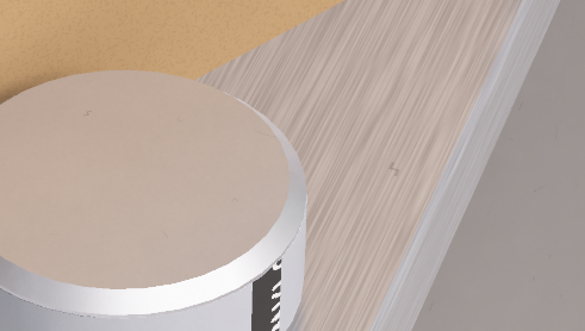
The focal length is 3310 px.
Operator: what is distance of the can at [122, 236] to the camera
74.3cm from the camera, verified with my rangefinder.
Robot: 74.3cm
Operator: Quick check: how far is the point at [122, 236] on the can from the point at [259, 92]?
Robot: 10.6cm
